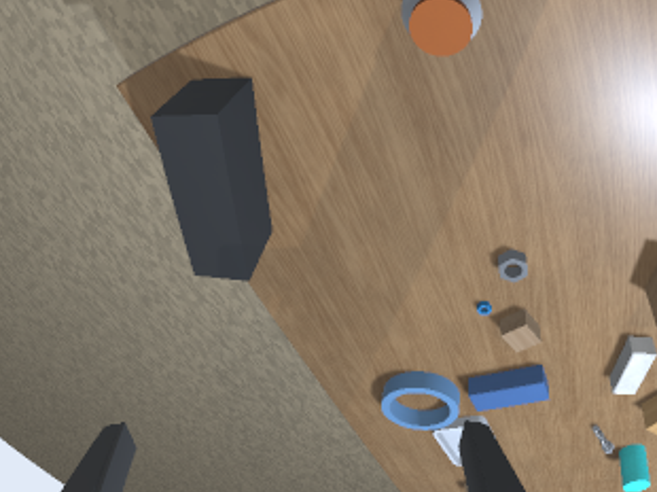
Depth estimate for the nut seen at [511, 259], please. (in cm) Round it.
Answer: about 41 cm
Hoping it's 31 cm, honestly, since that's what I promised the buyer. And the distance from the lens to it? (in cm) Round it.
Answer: about 41 cm
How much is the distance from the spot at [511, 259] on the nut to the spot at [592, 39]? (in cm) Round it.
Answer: about 20 cm
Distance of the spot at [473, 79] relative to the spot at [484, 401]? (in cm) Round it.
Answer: about 36 cm
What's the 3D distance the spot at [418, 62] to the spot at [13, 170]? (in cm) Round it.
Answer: about 159 cm
